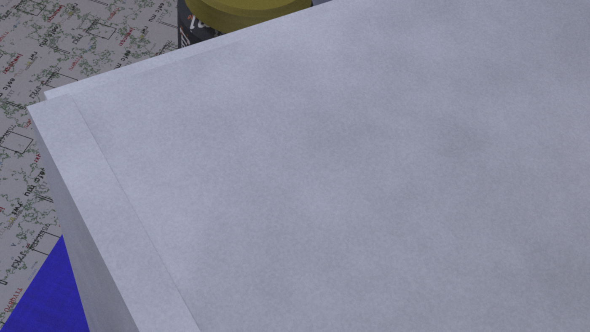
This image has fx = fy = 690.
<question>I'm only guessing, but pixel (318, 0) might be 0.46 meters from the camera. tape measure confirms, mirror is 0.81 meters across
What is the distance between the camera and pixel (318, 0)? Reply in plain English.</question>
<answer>It's 0.38 meters away.</answer>
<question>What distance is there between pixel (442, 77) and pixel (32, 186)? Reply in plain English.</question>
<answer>I get 1.25 meters.</answer>
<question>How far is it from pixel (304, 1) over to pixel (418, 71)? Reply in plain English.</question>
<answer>I get 0.1 meters.</answer>
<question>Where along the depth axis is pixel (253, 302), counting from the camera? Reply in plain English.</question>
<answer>Approximately 0.15 meters.</answer>
